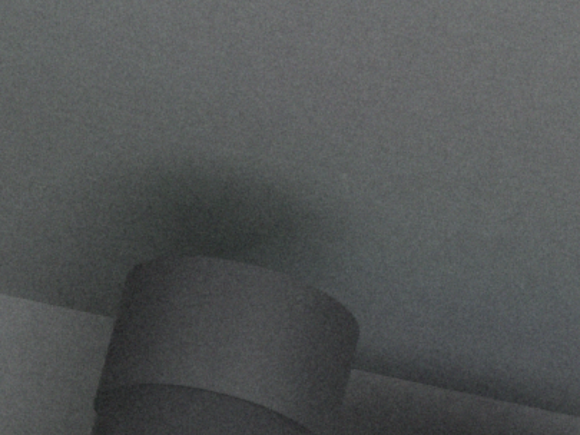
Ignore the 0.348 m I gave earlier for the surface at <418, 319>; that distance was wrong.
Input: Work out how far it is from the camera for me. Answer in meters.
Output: 0.638 m, roughly.
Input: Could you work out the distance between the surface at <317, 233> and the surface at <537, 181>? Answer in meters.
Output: About 0.058 m apart.
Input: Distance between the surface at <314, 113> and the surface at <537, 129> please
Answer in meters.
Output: Somewhere around 0.031 m.
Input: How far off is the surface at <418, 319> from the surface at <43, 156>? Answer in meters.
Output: roughly 0.072 m
